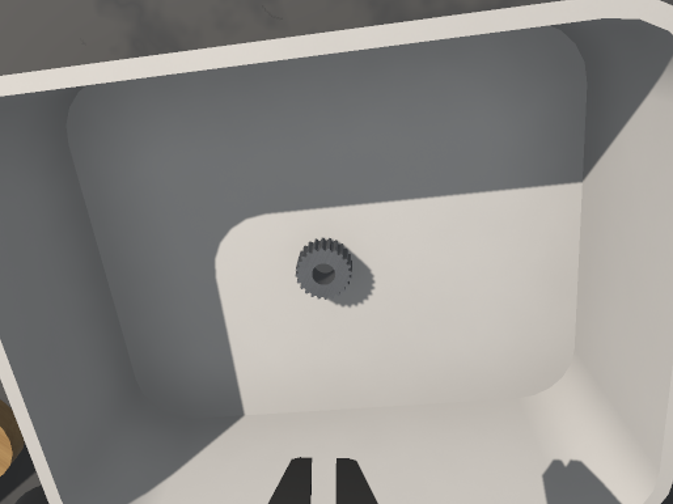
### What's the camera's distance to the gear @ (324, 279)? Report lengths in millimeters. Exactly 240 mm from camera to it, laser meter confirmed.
240

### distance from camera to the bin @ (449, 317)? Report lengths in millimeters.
253

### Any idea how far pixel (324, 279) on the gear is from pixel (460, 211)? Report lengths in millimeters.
65

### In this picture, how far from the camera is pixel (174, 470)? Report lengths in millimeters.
247

